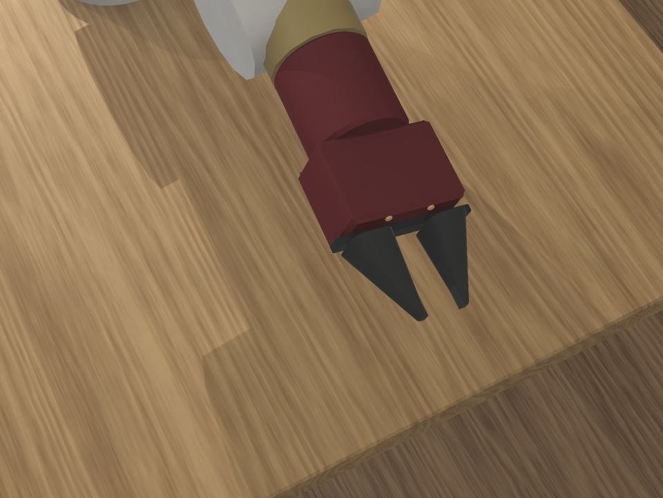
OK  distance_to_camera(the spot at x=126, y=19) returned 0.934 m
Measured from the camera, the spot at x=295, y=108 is 0.712 m away.
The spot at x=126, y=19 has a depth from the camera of 0.934 m.
